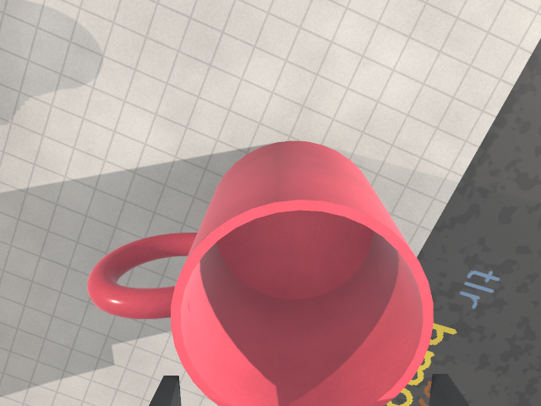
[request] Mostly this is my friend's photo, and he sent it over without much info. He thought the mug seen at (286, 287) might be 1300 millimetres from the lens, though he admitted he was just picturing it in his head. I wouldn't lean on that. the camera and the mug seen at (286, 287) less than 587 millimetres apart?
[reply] Yes.
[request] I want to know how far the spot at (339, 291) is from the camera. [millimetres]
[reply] 231 millimetres.
